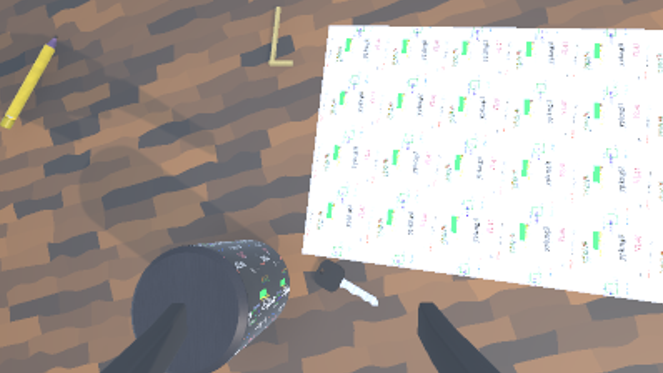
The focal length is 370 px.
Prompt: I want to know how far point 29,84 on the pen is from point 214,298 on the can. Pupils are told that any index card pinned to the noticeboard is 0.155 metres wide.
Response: Around 0.34 metres.

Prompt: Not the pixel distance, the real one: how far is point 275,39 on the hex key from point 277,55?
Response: approx 0.016 metres

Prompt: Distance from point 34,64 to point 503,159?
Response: Looks like 0.468 metres.

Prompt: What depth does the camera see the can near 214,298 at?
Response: The camera is 0.209 metres from the can near 214,298.

